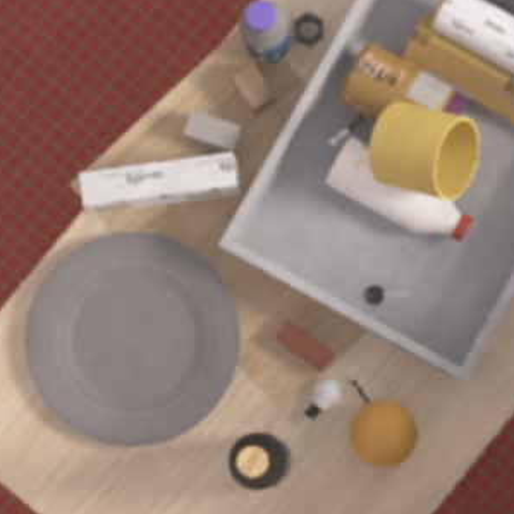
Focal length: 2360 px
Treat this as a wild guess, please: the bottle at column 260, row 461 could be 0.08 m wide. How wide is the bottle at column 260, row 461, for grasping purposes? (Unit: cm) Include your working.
Distance from the camera ≈ 241.4 cm
Edge pixels: (229, 460), (291, 460)
Apparent size = 291 − 229 = 62 px
Actual size = distance from the camera × apparent size ÷ focal length = 241.4 × 62 ÷ 2360 = 6.3 cm
